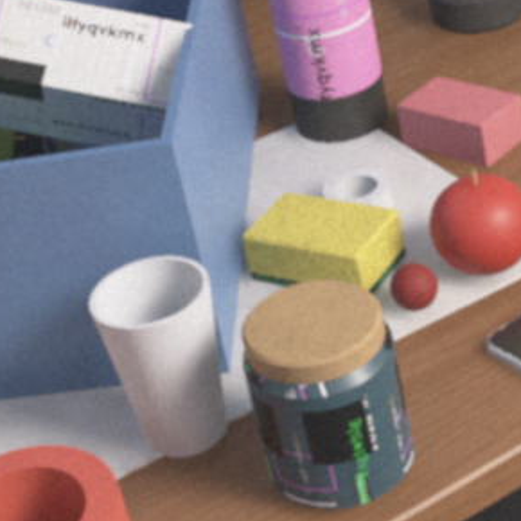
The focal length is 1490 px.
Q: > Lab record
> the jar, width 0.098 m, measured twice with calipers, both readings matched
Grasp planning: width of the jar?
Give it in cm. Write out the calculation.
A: Real size = 9.8 cm (given)
So the width is 9.8 cm.
